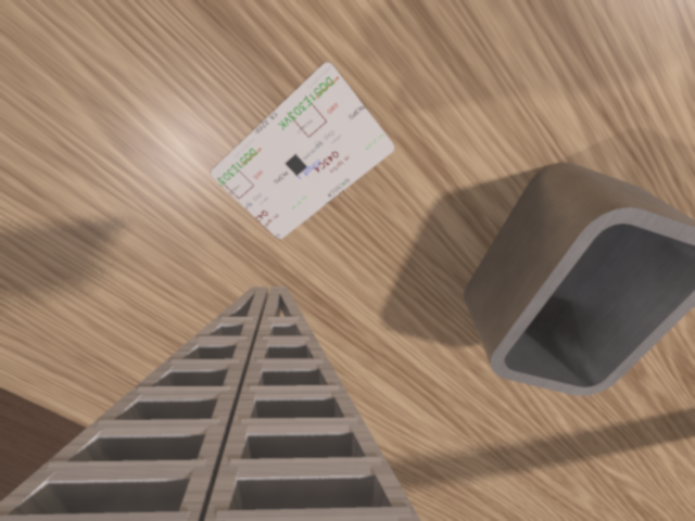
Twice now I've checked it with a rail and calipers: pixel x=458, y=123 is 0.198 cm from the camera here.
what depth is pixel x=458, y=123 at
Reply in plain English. It looks closer to 0.198 meters, so I'd double-check that 0.198 cm.
